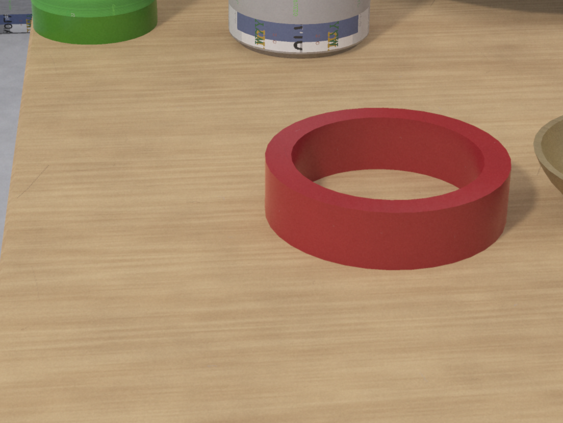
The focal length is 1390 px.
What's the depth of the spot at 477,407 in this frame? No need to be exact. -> 44 centimetres
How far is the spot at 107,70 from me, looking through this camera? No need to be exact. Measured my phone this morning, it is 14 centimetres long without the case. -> 69 centimetres
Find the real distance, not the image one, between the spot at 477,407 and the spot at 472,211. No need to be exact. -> 10 centimetres
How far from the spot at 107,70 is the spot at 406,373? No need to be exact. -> 29 centimetres
